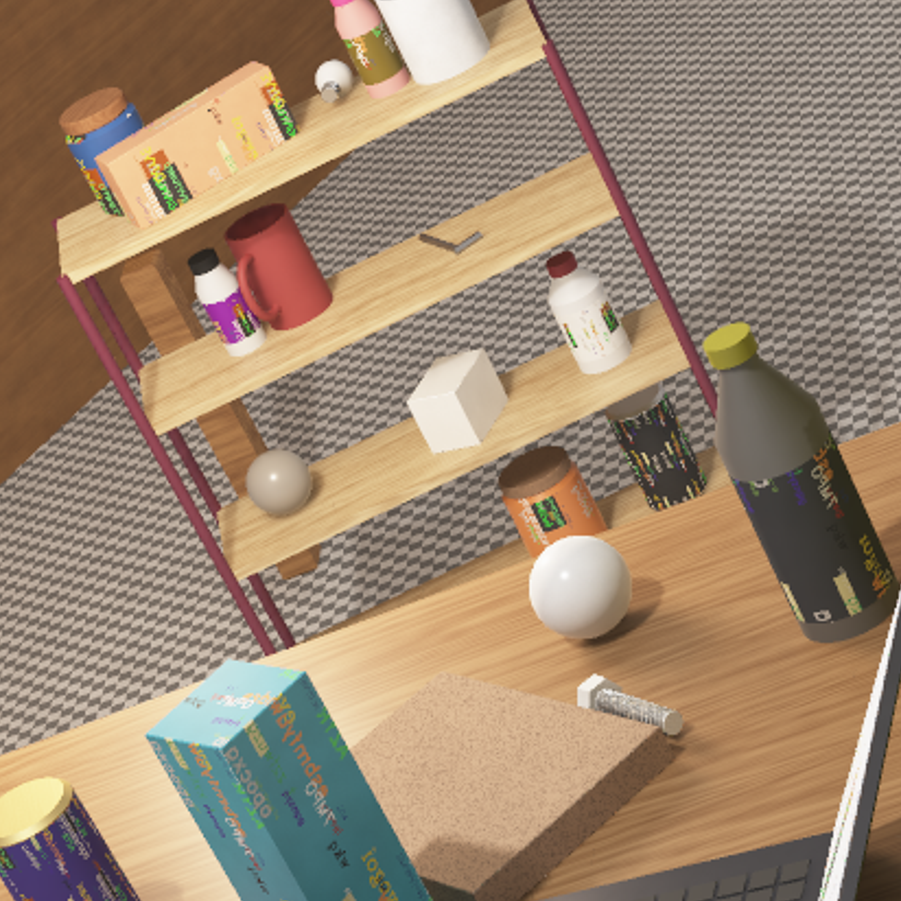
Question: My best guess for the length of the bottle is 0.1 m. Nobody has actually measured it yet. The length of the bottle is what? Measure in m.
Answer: 0.21 m.

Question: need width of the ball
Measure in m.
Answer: 0.06 m.

